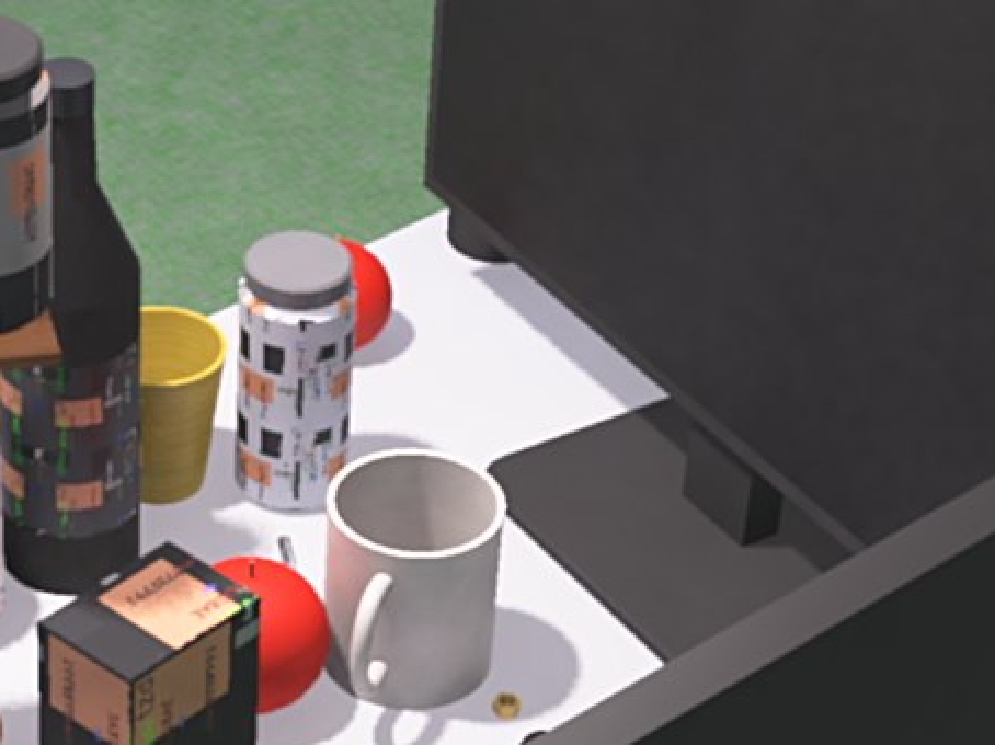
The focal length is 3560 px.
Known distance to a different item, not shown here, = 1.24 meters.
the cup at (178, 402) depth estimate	1.93 meters
